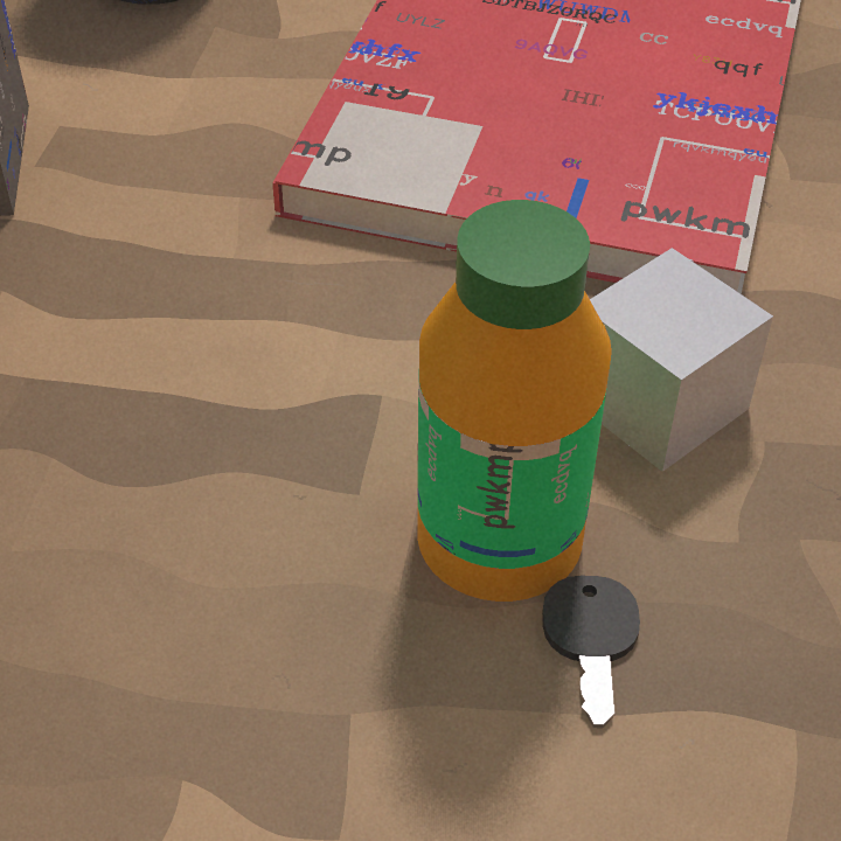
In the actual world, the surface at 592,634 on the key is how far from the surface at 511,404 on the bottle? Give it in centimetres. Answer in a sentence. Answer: The Euclidean distance from the surface at 592,634 on the key to the surface at 511,404 on the bottle measures 7.9 cm.
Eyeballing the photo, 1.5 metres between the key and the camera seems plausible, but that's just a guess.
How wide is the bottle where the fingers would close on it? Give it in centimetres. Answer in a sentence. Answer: The physical width of the bottle comes out to 4.5 cm.
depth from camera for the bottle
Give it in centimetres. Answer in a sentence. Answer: The range from the camera to the bottle is 32.9 cm.
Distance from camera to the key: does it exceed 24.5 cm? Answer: yes
